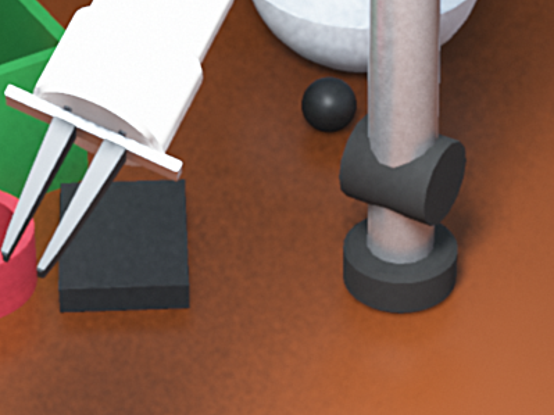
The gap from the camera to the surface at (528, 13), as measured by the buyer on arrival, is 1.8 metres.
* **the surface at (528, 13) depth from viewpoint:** 1.8 metres
